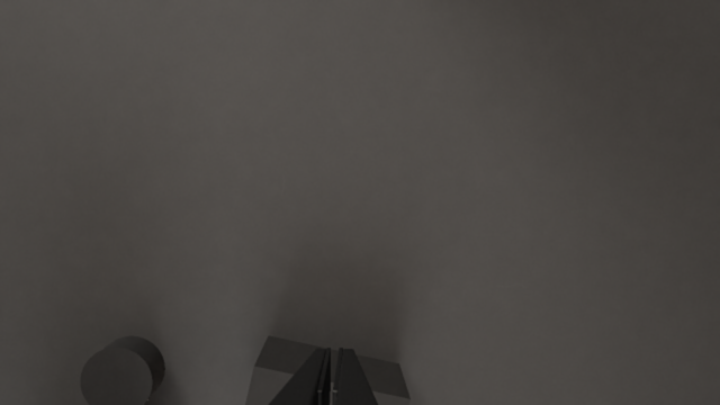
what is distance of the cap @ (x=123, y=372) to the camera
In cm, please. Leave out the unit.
20

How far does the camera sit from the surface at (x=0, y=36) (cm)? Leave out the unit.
20.5

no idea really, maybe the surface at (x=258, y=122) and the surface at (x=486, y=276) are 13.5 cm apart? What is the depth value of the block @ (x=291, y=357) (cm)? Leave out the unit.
19.8

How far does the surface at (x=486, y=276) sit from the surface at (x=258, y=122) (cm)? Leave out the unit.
13

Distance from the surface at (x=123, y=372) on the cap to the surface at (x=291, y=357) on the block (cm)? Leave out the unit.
7.4

